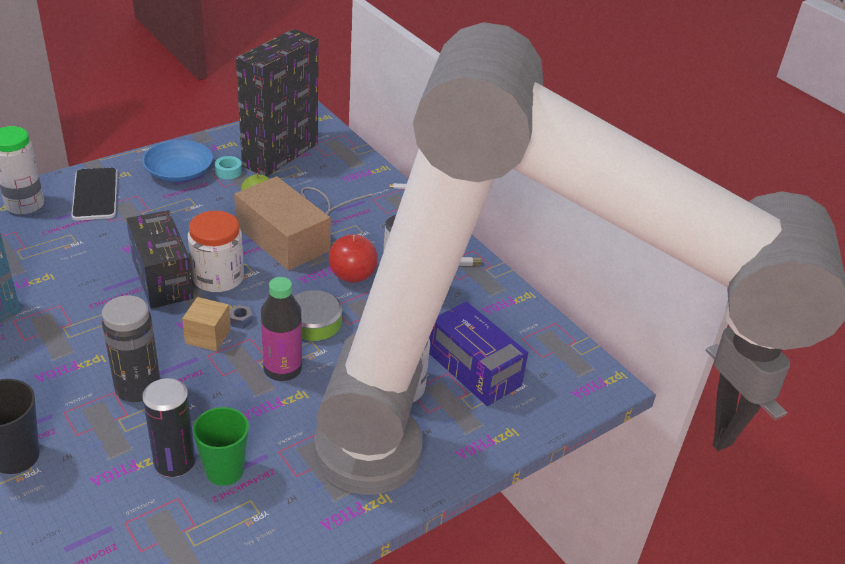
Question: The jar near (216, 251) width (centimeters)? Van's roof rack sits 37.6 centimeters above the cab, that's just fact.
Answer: 7.9 centimeters.

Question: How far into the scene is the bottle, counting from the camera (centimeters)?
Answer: 131 centimeters.

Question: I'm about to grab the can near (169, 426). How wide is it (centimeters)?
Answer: 5.2 centimeters.

